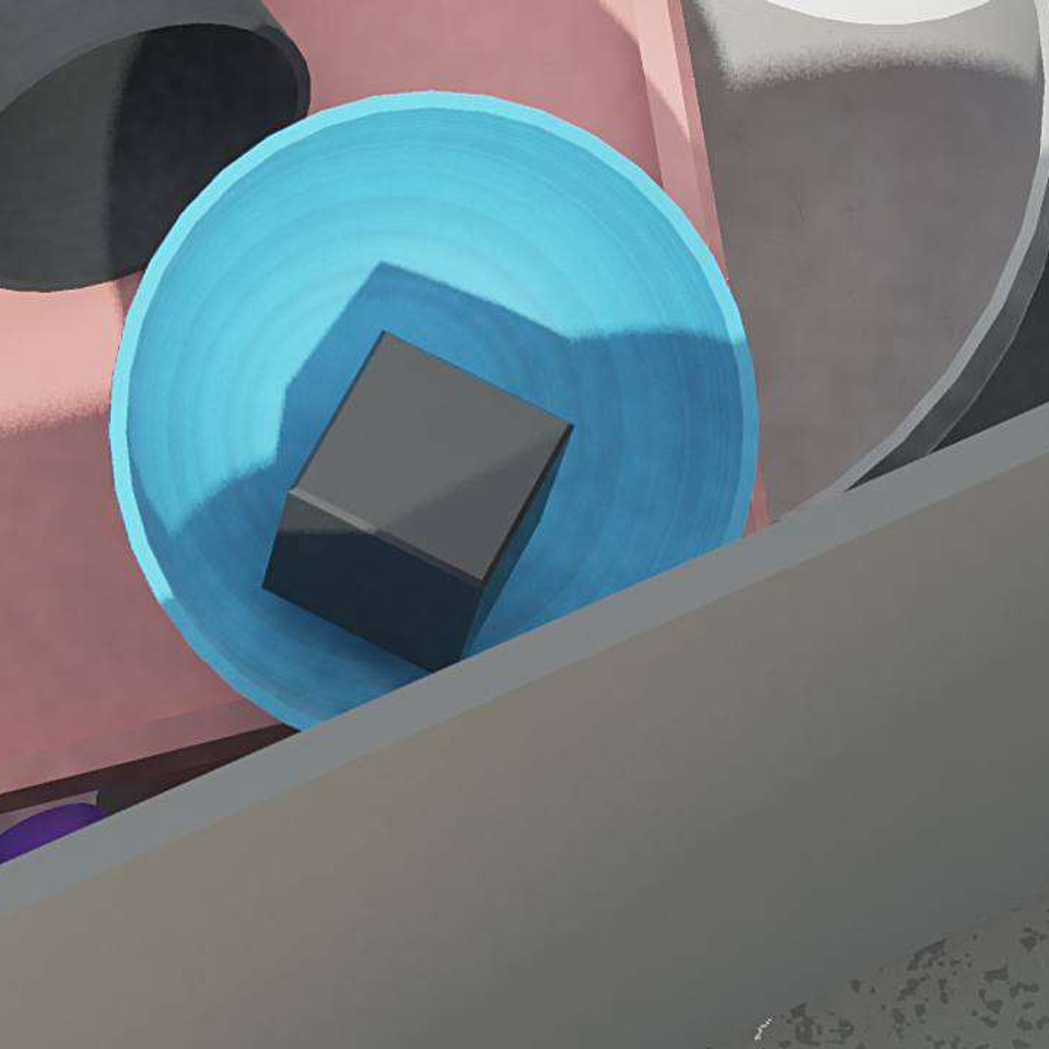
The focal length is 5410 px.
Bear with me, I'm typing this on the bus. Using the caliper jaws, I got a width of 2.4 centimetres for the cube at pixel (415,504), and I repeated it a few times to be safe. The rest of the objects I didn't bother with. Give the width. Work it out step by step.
Physical size ≈ 2.4 cm (as stated)
There's nothing to calculate: the width is 2.4 cm.
